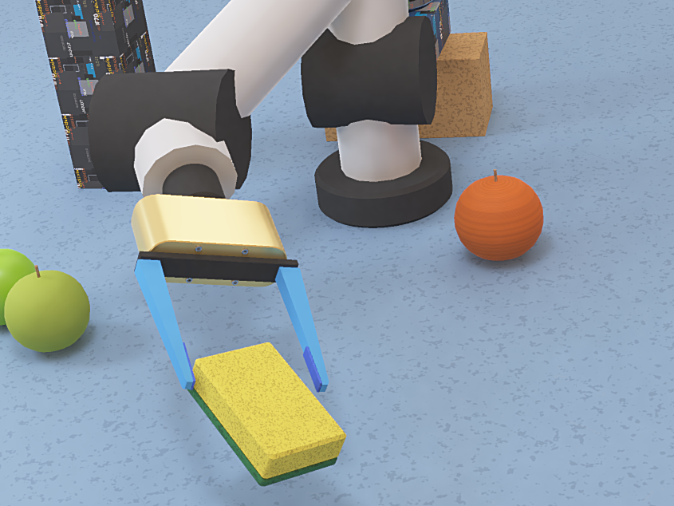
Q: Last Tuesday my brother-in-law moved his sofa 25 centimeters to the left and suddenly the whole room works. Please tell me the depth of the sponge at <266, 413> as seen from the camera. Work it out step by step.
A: Physical span ≈ 6.2 cm
Edge pixels: (226, 441), (303, 383)
Apparent span = √((303 - 226)² + (441 - 383)²) = 96 px
Focal length ≈ 1430 px
Distance from the camera = focal length × physical span / apparent span = 1430 × 6.2 / 96 = 92.4 cm
